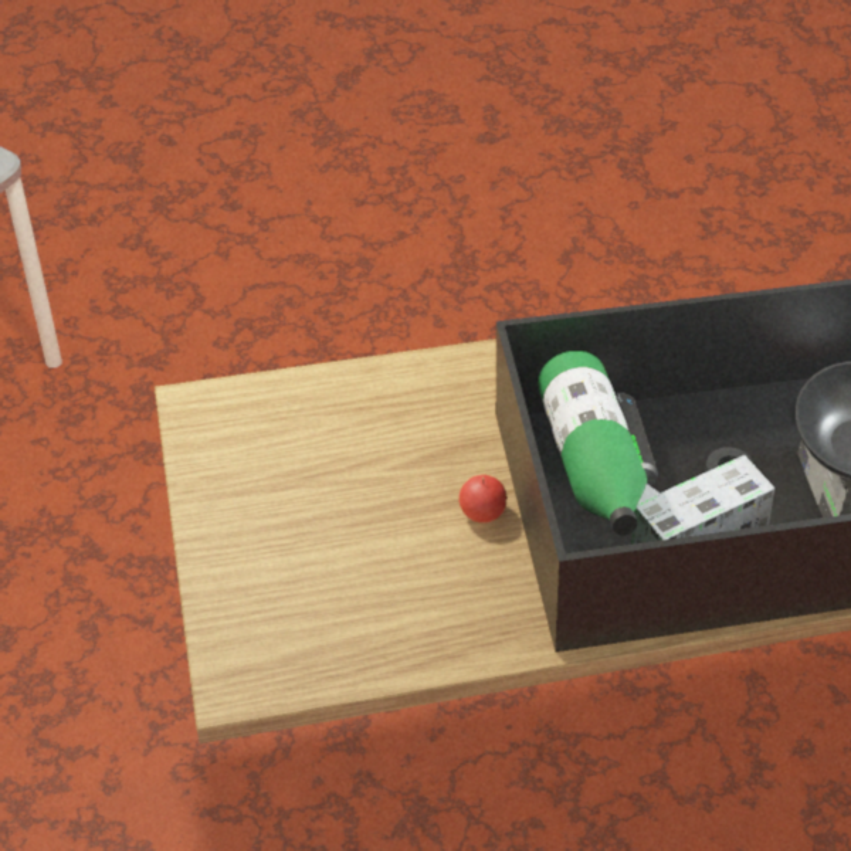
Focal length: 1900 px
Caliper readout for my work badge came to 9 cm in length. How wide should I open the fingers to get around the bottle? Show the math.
Distance from the camera ≈ 228.2 cm
Endpoints: (562, 456), (627, 431)
Span in the image = √((627 - 562)² + (456 - 431)²) = 70 px
Real span = distance from the camera × span in the image / focal length = 228.2 × 70 / 1900 = 8.4 cm
